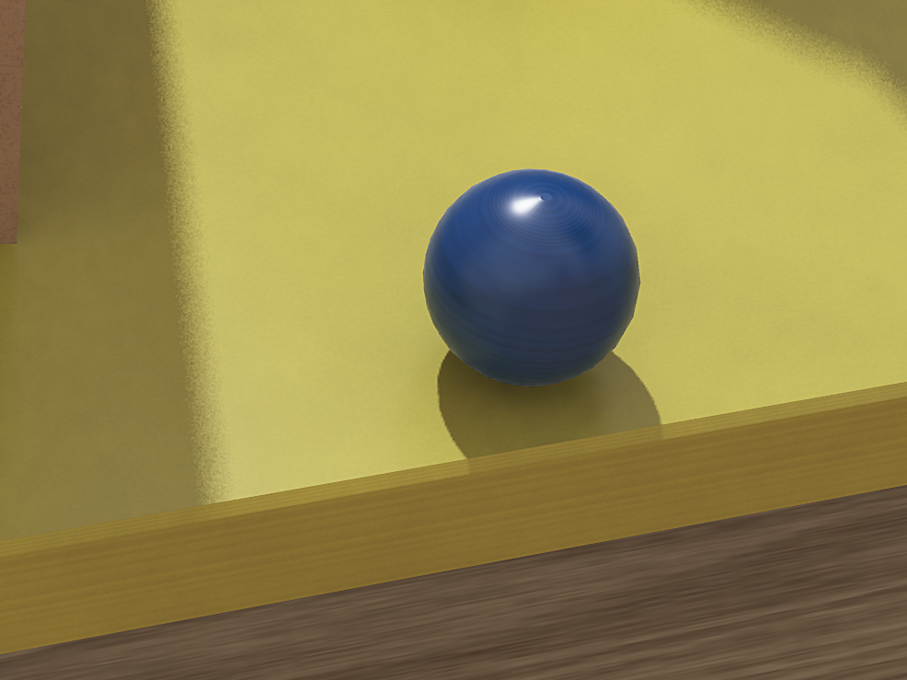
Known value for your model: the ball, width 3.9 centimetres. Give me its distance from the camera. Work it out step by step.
True span ~ 3.9 cm (your figure)
Edges: (434, 326), (628, 229)
Span in pixels = sqrt((628 - 434)**2 + (326 - 229)**2) = 217 px
Focal length ~ 3490 px
Depth = focal length * true span / span in pixels = 3490 * 3.9 / 217 = 62.7 cm
